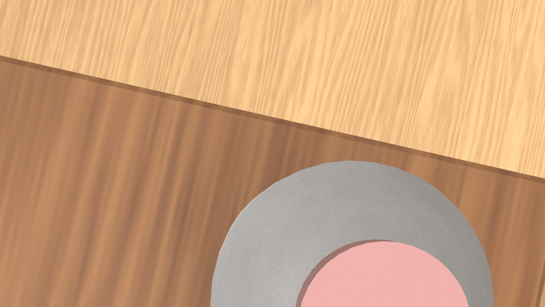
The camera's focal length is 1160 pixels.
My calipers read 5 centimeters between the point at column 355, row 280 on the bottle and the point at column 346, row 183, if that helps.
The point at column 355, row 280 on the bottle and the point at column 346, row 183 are 5 centimeters apart.
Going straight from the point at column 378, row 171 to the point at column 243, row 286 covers 4 centimeters.
